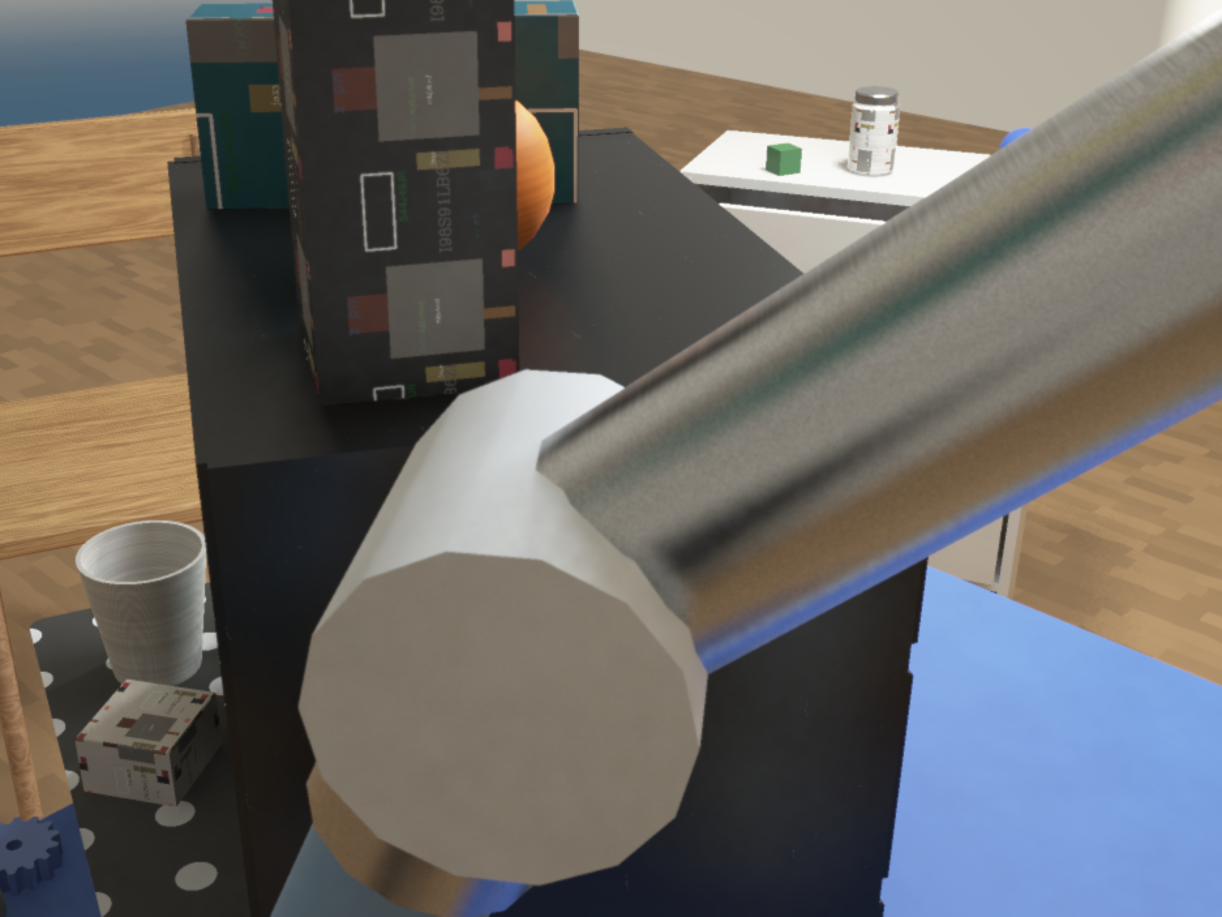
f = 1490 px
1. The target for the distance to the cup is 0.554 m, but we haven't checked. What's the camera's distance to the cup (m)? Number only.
0.944
